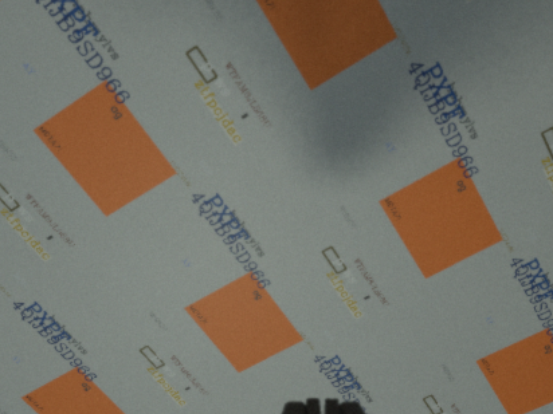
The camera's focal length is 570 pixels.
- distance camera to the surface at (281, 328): 15.7 cm
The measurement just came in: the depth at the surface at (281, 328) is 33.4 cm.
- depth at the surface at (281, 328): 33.4 cm
